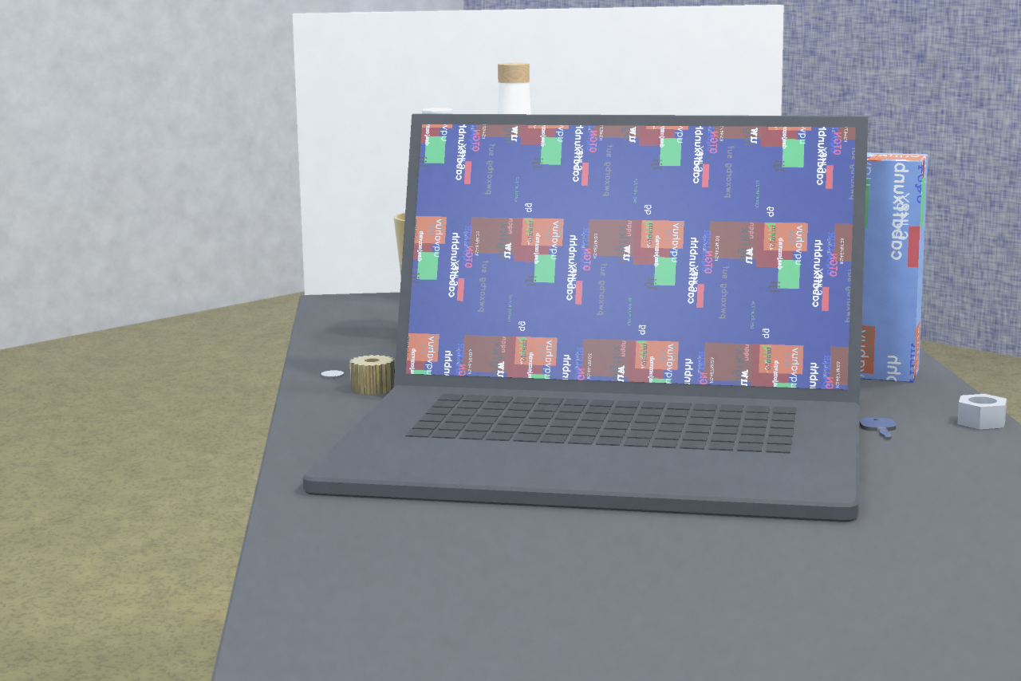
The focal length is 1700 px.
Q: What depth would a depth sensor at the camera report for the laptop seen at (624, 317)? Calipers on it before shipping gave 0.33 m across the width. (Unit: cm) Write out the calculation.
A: Actual size ≈ 33.0 cm, as given
Endpoints: (399, 307), (861, 319)
Apparent size = sqrt((861 - 399)^2 + (319 - 307)^2) = 462 px
Distance from the camera = focal length * actual size / apparent size = 1700 * 33.0 / 462 = 121.4 cm
